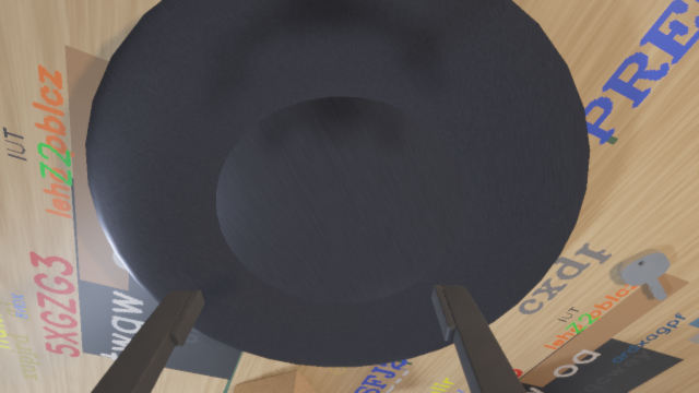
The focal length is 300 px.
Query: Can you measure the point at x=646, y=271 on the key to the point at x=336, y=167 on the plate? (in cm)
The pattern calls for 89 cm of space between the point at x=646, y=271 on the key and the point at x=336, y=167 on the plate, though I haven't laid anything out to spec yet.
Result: 19.6
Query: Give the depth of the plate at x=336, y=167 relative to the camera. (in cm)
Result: 13.9
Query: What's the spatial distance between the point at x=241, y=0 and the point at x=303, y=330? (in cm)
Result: 17.6
